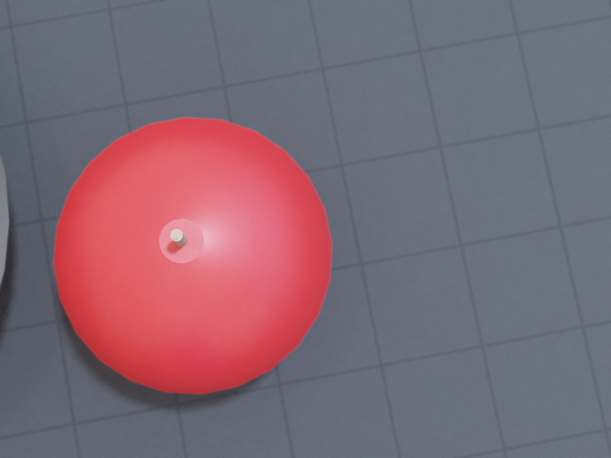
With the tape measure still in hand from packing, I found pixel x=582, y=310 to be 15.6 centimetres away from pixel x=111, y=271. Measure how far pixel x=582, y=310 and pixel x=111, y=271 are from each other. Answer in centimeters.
15.6 centimetres

